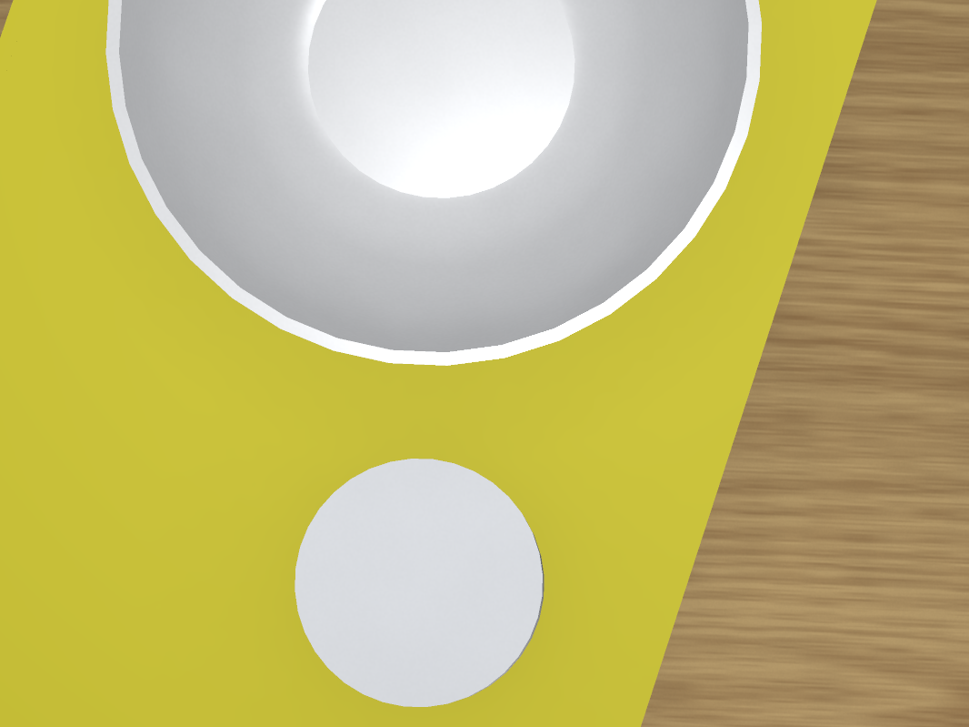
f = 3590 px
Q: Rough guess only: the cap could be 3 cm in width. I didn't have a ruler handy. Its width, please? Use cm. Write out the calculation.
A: Depth ≈ 82.9 cm
Edges: (301, 622), (536, 543)
Size in the image = √((536 − 301)² + (622 − 543)²) = 248 px
True size = depth × size in the image ÷ focal length = 82.9 × 248 ÷ 3590 = 5.7 cm
